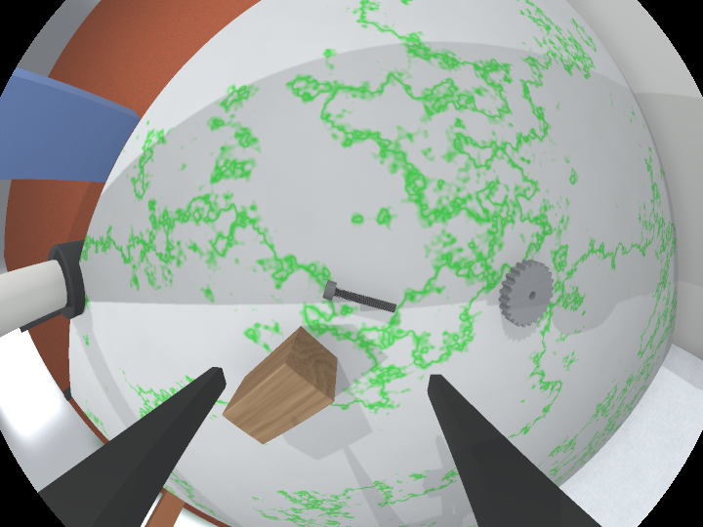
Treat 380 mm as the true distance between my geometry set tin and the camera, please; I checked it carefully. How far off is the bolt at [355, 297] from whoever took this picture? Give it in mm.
143 mm.
